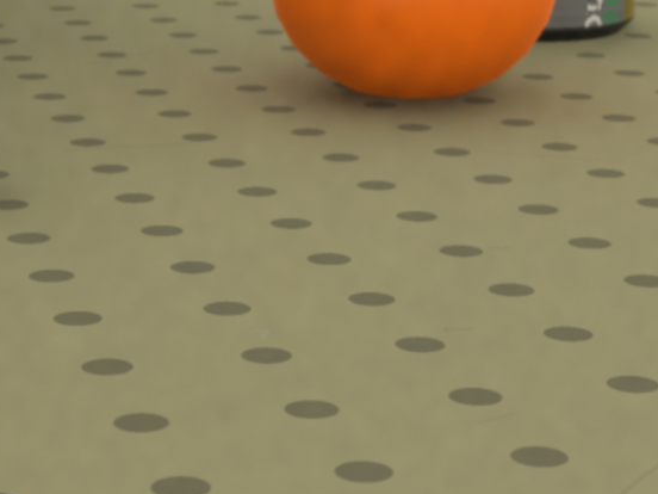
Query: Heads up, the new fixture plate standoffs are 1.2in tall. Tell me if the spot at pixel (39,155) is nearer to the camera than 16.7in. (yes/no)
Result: no
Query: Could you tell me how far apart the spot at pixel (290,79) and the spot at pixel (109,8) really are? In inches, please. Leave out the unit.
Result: 4.9
